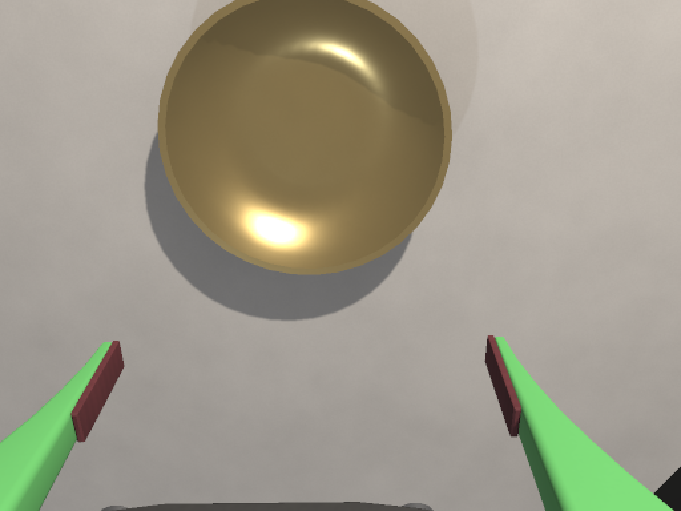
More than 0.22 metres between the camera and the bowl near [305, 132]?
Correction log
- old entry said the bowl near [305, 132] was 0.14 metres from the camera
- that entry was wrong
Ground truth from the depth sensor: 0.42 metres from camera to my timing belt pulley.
yes
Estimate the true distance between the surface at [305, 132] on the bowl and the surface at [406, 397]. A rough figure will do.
0.15 metres
